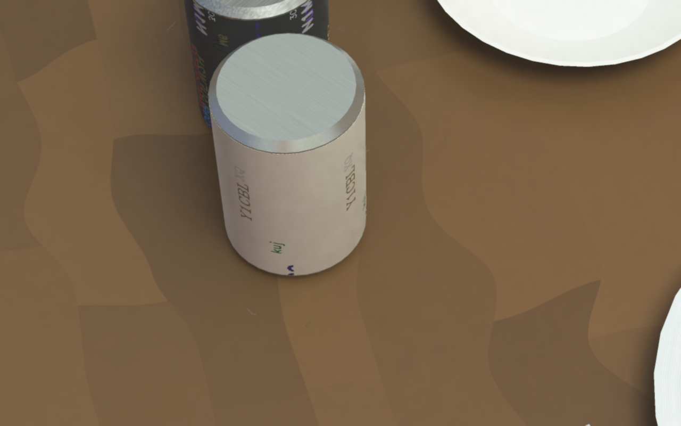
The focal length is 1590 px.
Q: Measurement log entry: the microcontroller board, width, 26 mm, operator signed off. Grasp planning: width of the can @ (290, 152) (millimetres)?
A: Around 72 mm.
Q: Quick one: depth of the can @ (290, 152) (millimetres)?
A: Around 729 mm.
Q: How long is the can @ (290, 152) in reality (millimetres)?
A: Around 126 mm.
